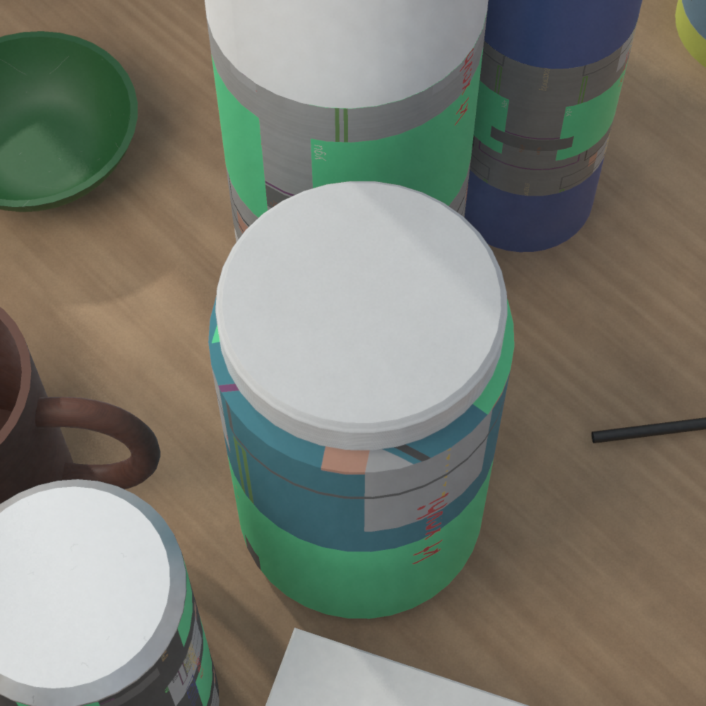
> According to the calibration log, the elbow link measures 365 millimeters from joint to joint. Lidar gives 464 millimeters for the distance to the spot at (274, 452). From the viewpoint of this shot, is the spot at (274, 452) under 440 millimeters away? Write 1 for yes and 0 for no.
0
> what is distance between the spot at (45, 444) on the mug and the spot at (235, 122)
136 millimeters
